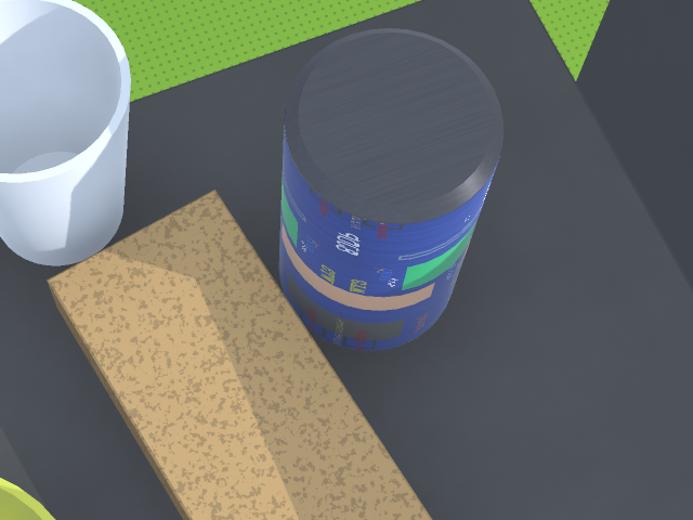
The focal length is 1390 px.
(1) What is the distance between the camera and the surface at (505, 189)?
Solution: The depth is 54.1 centimetres.
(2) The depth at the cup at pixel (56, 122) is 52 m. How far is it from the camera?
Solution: I think there's been a mix-up: it looks like 51.5 centimetres, not 52 m.
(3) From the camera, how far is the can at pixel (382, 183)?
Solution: Depth: 40.2 centimetres.
